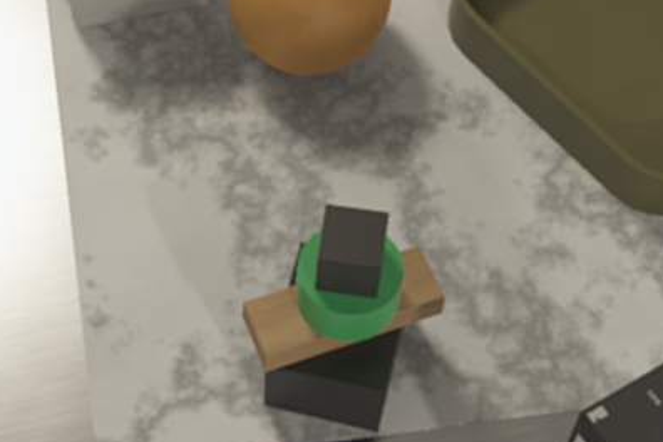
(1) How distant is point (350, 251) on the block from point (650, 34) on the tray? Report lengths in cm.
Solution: 26.7 centimeters.
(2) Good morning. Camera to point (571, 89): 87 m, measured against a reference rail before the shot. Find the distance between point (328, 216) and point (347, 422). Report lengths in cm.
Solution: 11.2 centimeters.
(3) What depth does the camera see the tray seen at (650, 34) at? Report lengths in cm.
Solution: 89 centimeters.
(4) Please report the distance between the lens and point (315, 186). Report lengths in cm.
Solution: 83.7 centimeters.
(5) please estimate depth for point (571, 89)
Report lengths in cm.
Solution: It looks closer to 87 centimeters, so I'd double-check that 87 m.
